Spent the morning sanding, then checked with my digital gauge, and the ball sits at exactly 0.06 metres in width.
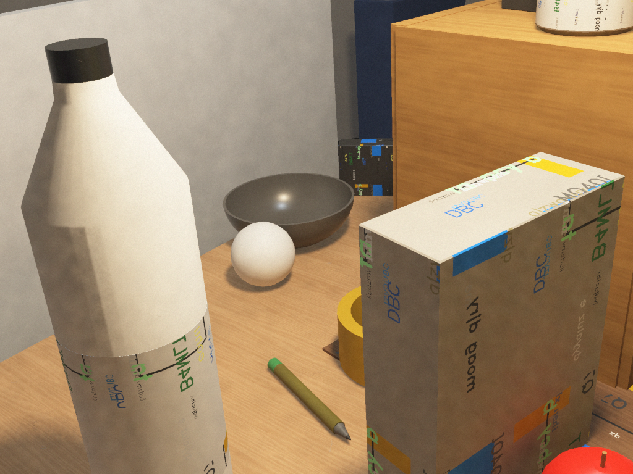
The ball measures 0.06 metres across.
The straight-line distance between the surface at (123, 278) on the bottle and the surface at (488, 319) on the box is 0.18 metres.
